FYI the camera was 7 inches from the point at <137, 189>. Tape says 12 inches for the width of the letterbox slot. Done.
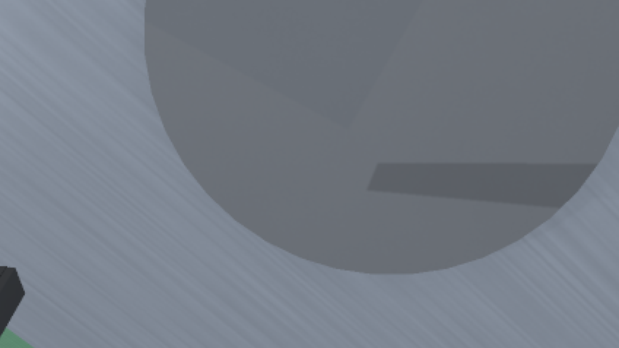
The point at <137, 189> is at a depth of 7 inches.
